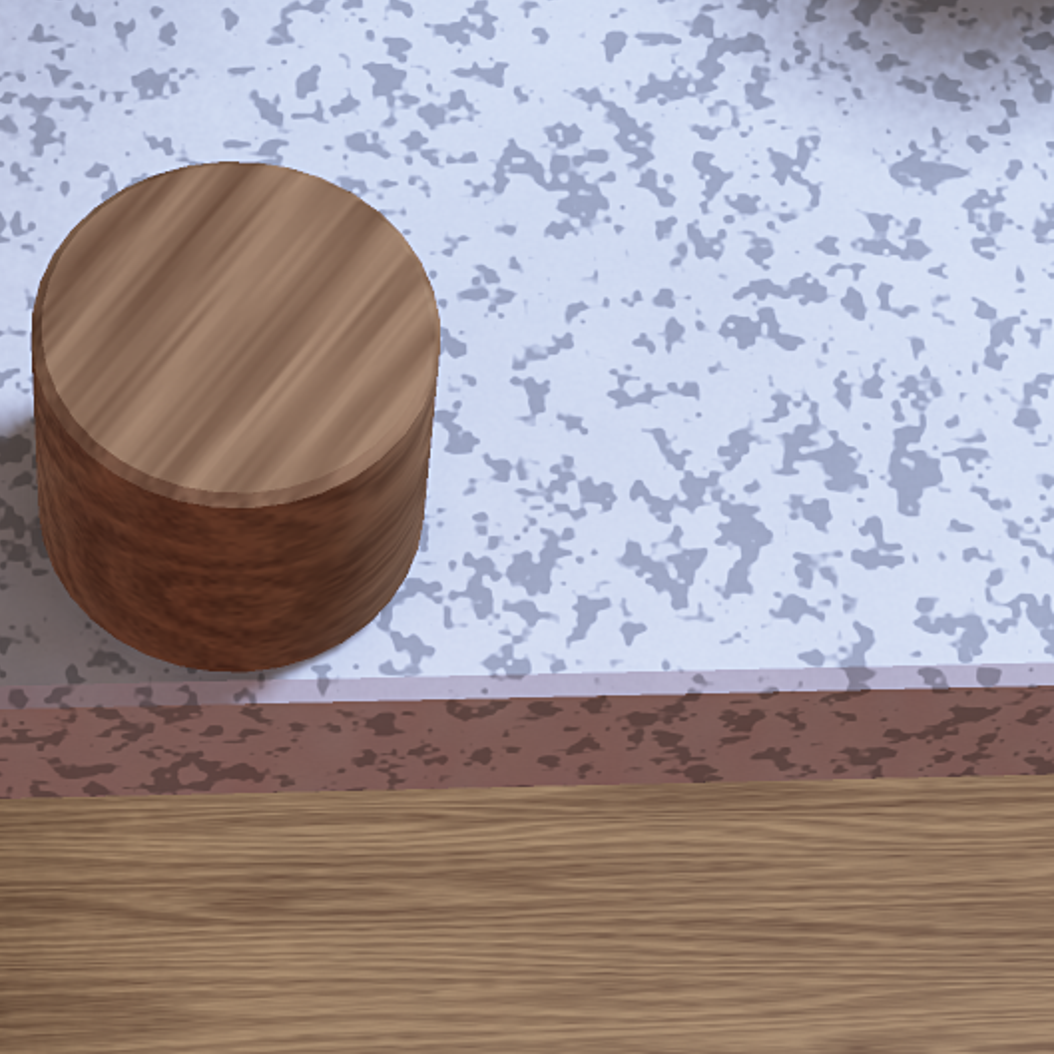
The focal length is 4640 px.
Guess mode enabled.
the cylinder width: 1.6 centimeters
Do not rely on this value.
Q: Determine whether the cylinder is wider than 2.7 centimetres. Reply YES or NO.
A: YES
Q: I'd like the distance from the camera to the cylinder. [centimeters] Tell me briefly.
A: 50.8 centimetres or so.
